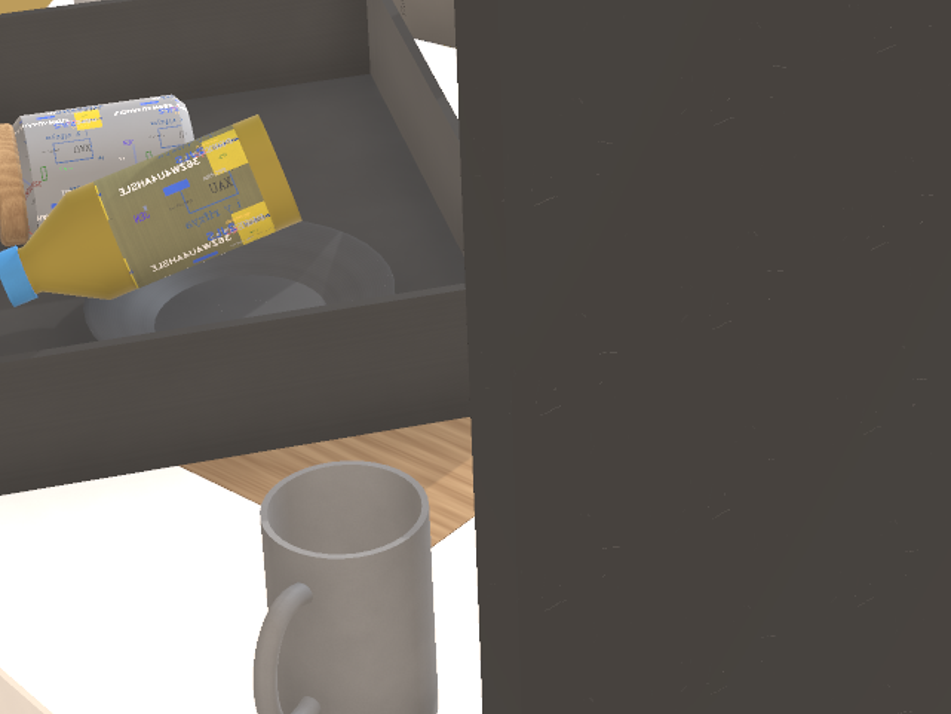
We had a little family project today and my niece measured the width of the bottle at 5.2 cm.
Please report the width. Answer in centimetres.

5.2

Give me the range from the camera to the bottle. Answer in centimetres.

131.3

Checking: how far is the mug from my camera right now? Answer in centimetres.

104.1

